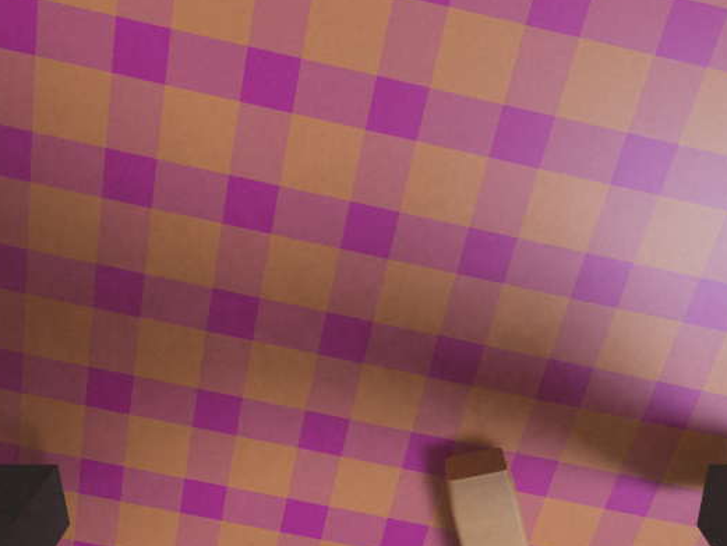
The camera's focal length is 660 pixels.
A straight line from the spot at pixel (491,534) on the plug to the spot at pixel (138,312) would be 6.8 centimetres long.
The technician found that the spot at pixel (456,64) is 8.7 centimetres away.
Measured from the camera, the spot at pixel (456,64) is 8.7 centimetres away.
